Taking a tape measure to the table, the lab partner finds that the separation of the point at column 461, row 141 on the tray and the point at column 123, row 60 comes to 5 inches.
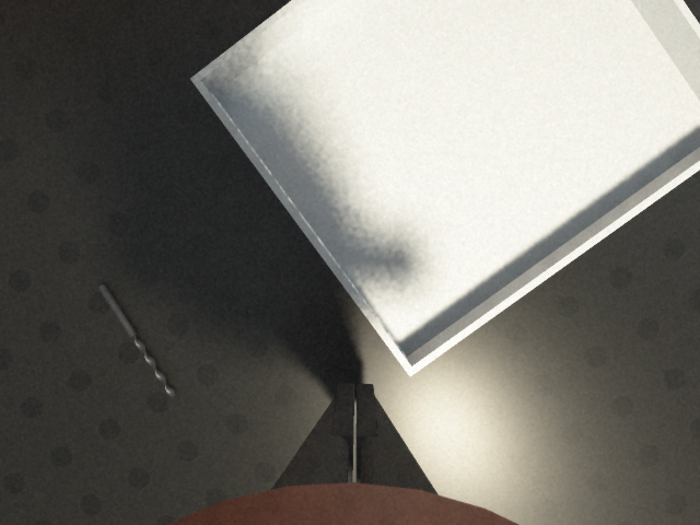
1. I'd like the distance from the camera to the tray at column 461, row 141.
5 inches
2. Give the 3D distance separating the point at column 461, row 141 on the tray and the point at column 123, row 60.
5 inches
